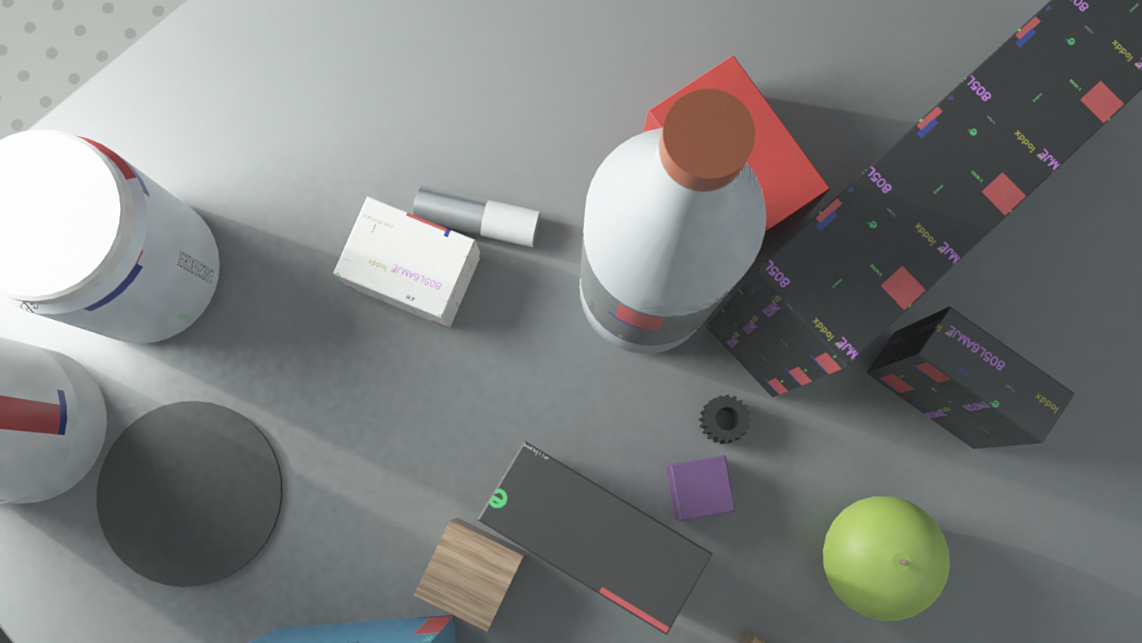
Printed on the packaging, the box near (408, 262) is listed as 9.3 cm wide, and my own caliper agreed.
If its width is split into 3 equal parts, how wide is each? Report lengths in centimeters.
That comes to 3.1 cm.
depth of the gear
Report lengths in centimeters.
87.6 cm.
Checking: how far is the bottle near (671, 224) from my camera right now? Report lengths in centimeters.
It's 59.3 cm away.
